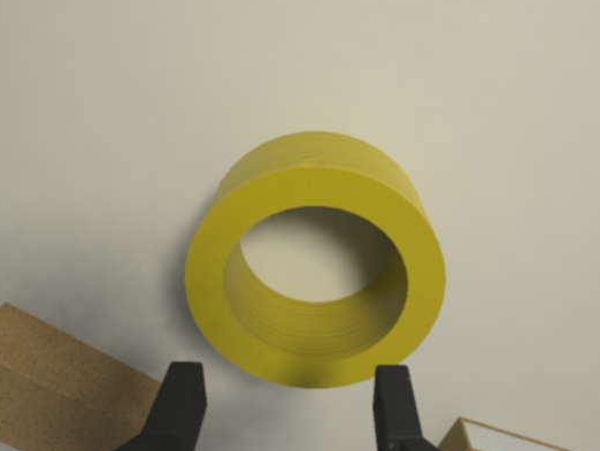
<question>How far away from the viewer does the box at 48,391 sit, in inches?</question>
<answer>10 inches.</answer>
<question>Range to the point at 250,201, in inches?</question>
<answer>7.6 inches.</answer>
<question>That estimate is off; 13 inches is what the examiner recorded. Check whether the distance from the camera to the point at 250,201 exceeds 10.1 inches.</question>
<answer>Yep.</answer>
